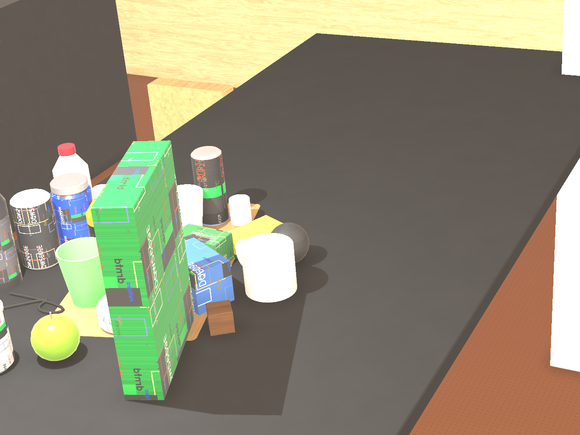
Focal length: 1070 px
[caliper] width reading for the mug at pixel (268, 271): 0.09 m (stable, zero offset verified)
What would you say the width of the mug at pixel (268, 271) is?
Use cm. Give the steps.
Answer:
Physical span = 9.0 cm, as given
There's nothing to calculate: the width is 9.0 cm.
